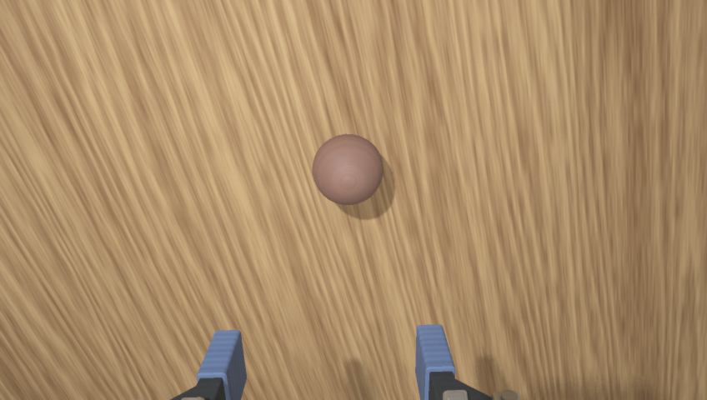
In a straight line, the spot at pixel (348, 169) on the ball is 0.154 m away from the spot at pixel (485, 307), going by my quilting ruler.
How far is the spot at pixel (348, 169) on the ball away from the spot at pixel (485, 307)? 0.154 m
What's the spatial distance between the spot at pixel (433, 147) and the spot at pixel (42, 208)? 0.244 m
